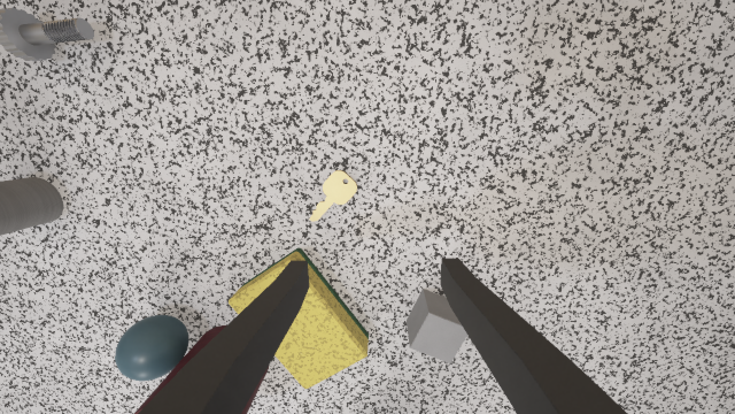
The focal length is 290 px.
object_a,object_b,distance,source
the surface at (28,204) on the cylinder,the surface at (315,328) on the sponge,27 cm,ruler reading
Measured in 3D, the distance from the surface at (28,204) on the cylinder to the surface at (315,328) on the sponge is 27 cm.
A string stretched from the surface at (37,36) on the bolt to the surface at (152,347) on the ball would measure 26 cm.
